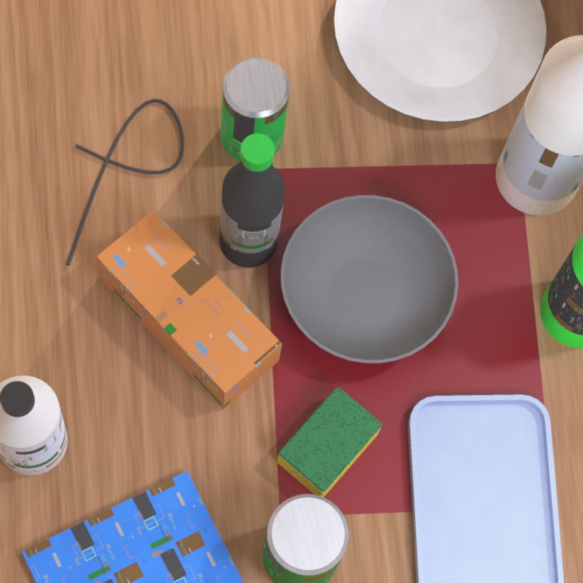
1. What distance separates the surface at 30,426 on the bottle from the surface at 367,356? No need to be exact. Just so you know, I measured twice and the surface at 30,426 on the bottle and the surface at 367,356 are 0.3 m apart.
It comes to 0.3 m.
